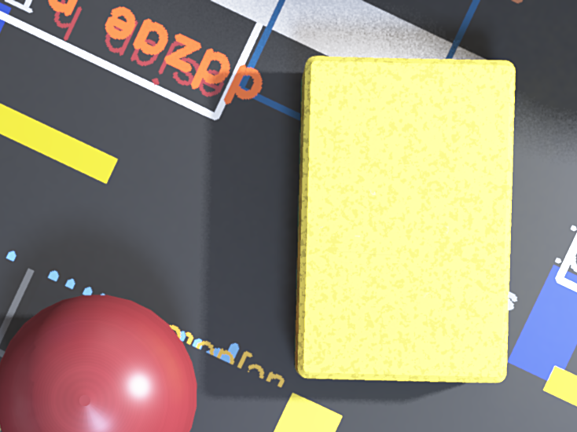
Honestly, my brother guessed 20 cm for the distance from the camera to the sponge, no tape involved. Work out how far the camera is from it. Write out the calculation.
Actual span: about 10.7 cm
Endpoints: (400, 379), (408, 58)
Apparent span = sqrt((408 - 400)^2 + (379 - 58)^2) = 321 px
Focal length: about 1280 px
Depth = focal length * actual span / apparent span = 1280 * 10.7 / 321 = 42.7 cm
